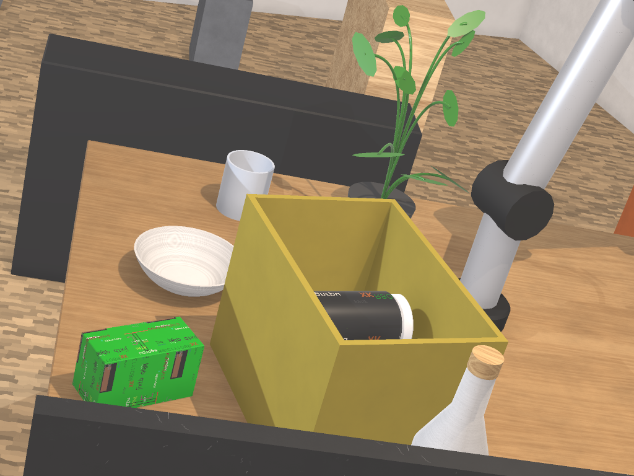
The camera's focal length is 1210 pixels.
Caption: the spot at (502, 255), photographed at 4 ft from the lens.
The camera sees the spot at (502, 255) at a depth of 4 ft.
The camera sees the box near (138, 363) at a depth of 3 ft.
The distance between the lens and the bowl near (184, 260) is 4 ft.
